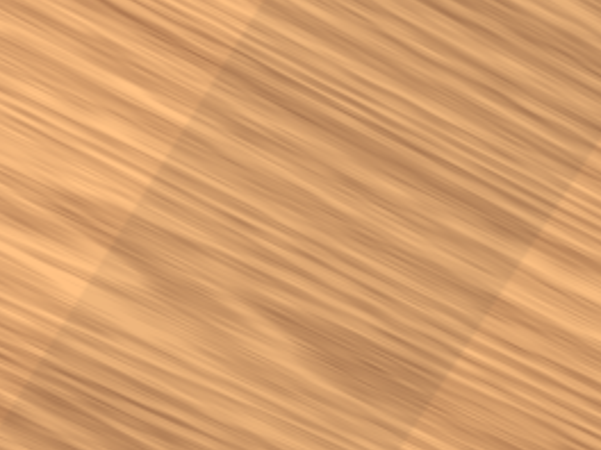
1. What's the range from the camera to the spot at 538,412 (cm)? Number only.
35.8
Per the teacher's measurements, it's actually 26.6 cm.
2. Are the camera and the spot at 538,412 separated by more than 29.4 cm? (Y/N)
N
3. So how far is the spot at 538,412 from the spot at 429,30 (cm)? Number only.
6.5
